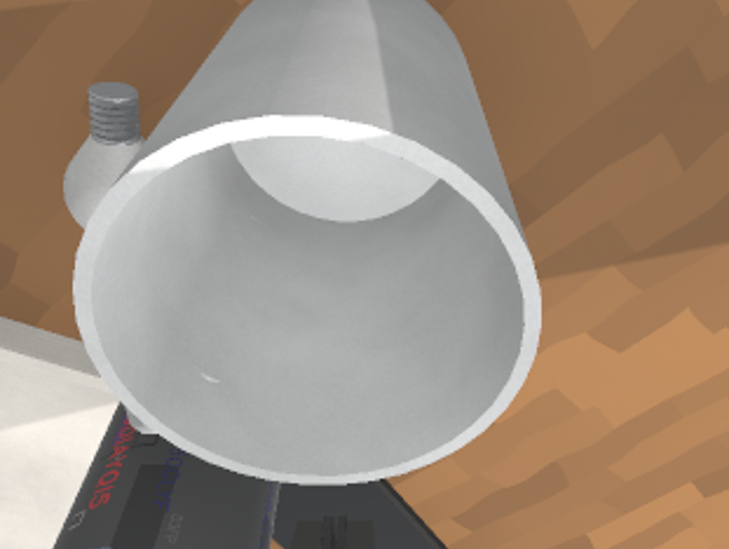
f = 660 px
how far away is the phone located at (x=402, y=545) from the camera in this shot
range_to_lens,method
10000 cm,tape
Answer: About 32.9 cm, going by the photo. Is 10000 cm a typo?
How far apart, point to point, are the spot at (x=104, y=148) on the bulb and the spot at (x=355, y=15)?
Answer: 9.1 cm
